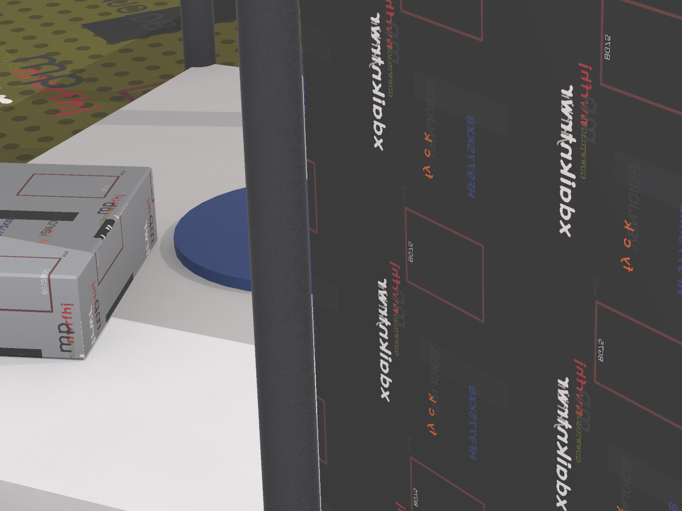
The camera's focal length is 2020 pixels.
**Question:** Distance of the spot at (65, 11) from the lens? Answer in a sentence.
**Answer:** Its depth is about 982 mm.

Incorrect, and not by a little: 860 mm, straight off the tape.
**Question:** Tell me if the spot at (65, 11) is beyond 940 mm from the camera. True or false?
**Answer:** False

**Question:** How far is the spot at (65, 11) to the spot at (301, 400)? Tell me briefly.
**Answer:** 481 mm

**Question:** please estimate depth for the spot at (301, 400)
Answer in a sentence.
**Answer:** It's 411 mm away.

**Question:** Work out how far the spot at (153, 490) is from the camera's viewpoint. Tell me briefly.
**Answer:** 457 mm.

